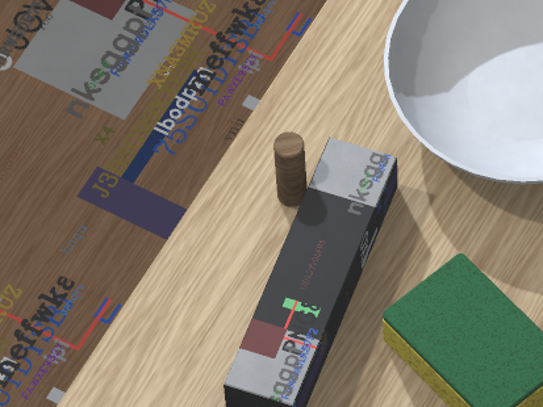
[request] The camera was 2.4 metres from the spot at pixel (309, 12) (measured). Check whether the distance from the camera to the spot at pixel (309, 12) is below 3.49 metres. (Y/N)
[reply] Y
